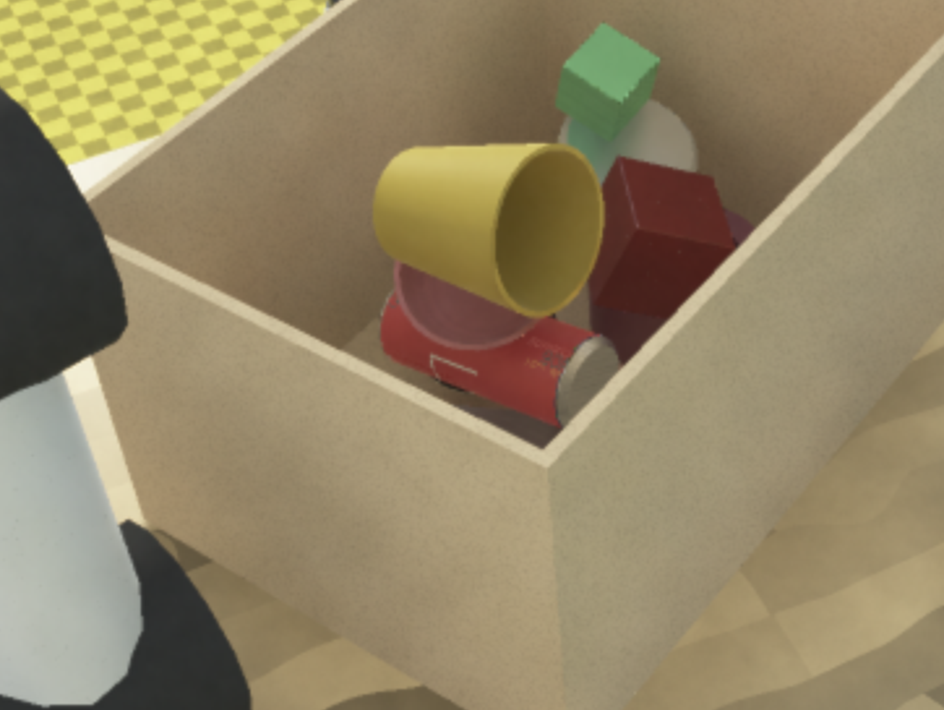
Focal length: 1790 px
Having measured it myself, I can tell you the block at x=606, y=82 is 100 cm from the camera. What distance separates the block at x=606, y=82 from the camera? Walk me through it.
Distance = 100.0 cm (as stated)
So the depth is 100.0 cm.
